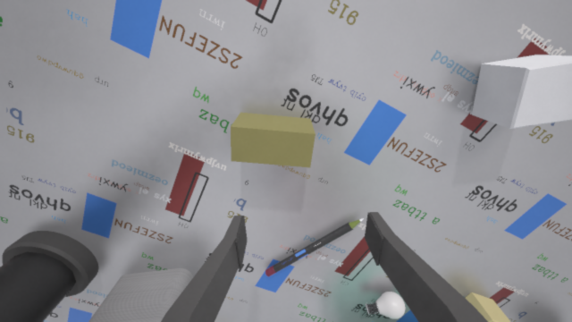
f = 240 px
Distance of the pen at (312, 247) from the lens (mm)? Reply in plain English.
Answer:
The depth is 264 mm.
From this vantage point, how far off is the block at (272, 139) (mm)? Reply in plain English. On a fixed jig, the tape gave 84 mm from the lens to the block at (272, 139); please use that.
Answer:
That's 84 mm.
